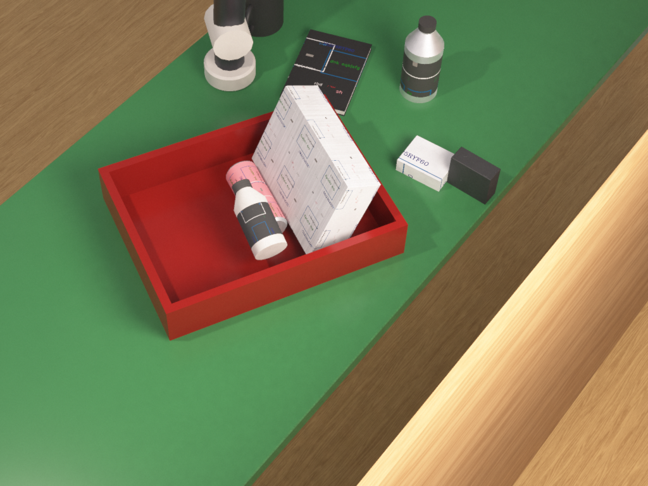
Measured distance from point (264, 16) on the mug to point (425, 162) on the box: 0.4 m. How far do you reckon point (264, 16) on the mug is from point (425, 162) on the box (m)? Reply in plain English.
Straight-line distance, point (264, 16) on the mug to point (425, 162) on the box: 0.4 m.
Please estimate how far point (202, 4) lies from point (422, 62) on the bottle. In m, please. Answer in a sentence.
Measured point to point, point (422, 62) on the bottle and point (202, 4) are 1.4 m apart.
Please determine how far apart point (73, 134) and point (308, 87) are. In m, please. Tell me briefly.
Point (73, 134) and point (308, 87) are 1.3 m apart.
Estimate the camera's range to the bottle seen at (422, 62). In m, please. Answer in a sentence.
The camera sees the bottle seen at (422, 62) at a depth of 1.9 m.
